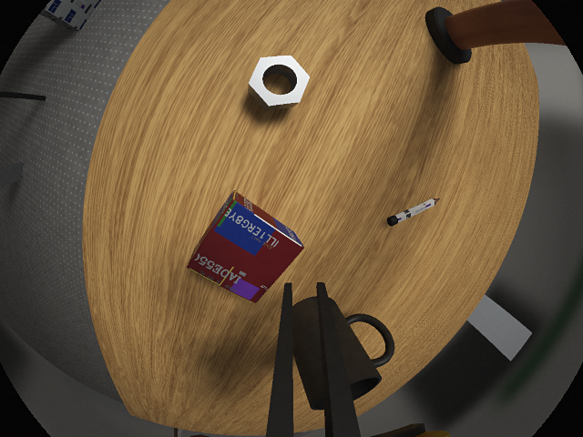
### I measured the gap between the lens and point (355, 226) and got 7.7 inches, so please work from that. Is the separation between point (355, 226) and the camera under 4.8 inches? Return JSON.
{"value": false}

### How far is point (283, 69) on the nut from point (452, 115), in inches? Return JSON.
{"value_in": 8.8}

